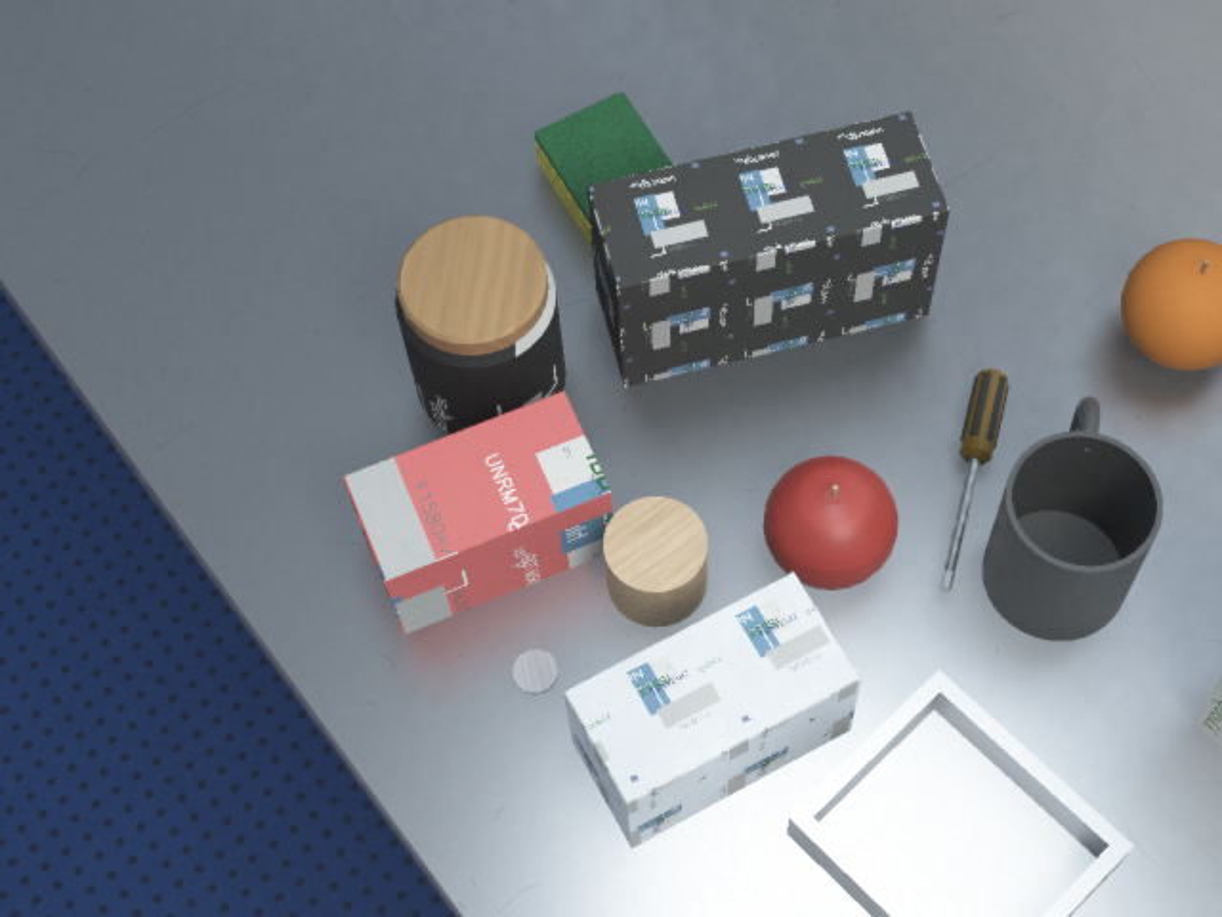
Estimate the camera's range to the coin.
101.8 centimeters
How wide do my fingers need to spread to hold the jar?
7.9 centimeters
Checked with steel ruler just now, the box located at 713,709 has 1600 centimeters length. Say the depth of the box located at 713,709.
92.8 centimeters
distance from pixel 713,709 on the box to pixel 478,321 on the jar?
22.2 centimeters
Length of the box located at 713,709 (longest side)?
I think there's been a mix-up: it looks like 13.5 centimeters, not 1600 centimeters.
